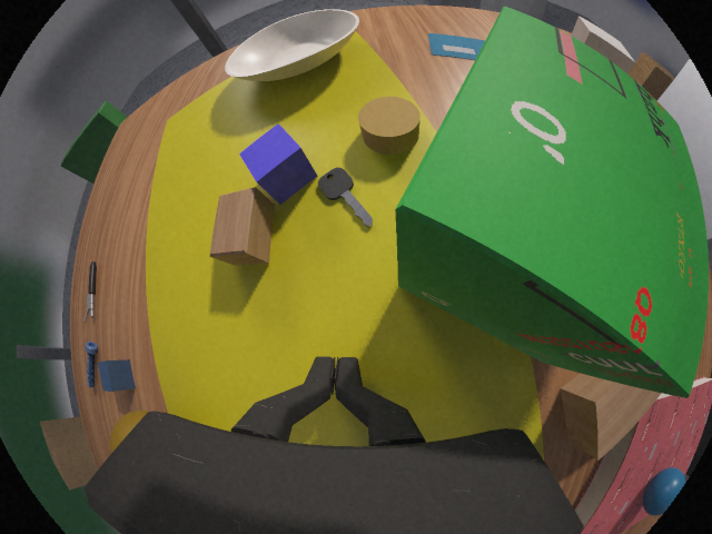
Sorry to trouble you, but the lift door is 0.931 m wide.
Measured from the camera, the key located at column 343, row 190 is 0.137 m away.
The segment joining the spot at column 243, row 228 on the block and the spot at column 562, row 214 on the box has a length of 0.128 m.
